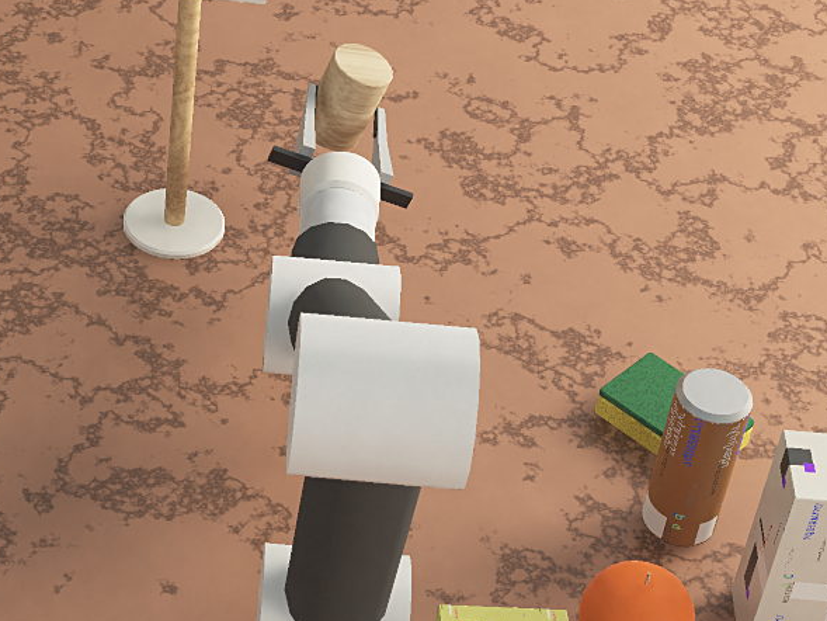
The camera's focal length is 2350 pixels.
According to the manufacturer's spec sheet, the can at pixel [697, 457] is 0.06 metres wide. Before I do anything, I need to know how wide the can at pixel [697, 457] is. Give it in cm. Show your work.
Physical size ≈ 6.0 cm (your figure)
So the width is 6.0 cm.
